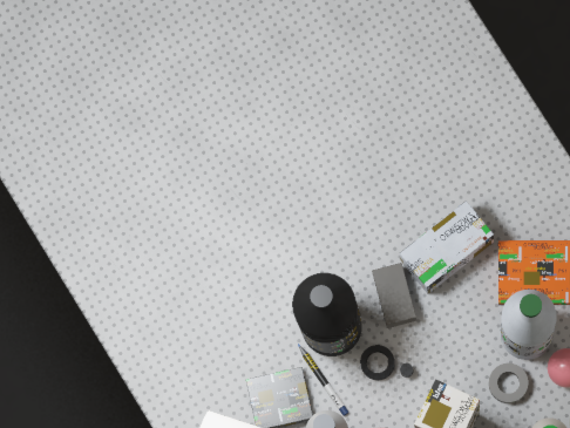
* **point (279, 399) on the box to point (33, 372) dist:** 97 centimetres
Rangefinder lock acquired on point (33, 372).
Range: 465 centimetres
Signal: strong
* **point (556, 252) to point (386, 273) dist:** 23 centimetres
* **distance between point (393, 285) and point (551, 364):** 23 centimetres
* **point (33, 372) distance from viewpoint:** 465 centimetres
